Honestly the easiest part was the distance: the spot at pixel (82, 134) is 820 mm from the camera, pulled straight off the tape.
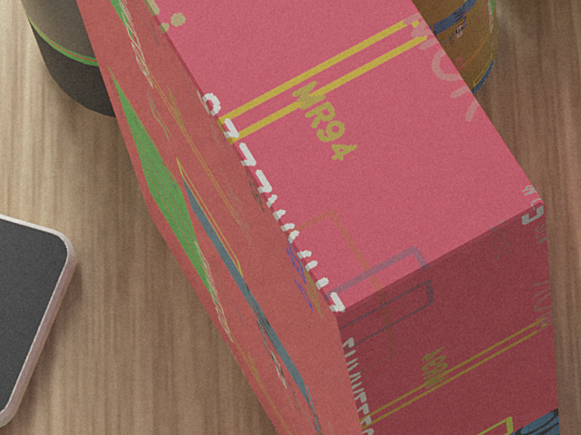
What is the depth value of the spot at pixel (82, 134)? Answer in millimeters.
820 mm
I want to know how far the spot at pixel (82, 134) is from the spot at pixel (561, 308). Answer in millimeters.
134 mm
